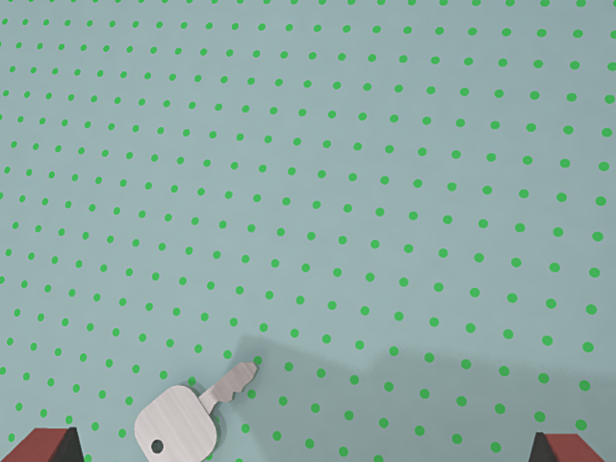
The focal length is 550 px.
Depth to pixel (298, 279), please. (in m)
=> 0.161 metres.
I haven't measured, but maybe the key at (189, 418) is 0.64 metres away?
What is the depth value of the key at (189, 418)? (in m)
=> 0.158 metres.
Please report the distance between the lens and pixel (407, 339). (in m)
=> 0.15 metres.
